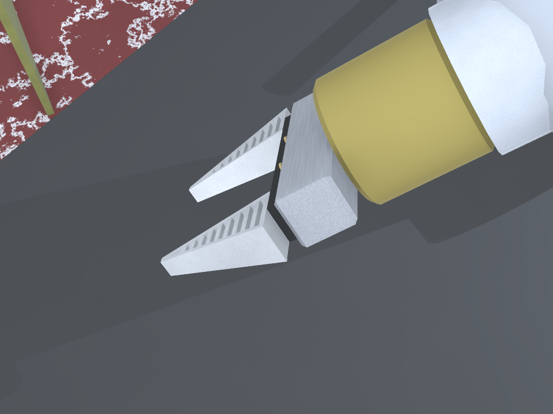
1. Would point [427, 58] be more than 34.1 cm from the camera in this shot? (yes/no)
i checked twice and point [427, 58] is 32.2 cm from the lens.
No.
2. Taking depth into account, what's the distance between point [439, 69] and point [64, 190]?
45.2 cm.
